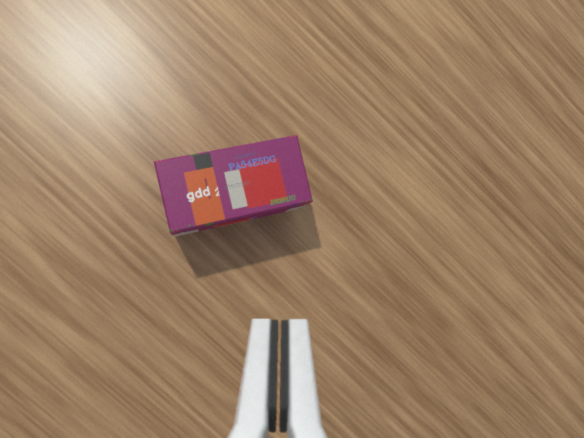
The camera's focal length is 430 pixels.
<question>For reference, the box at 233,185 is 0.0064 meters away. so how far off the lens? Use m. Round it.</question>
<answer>That 0.0064 meters doesn't fit this picture. I'd estimate 0.2 meters.</answer>
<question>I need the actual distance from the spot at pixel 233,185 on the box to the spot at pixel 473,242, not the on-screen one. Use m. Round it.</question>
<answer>~0.15 meters</answer>
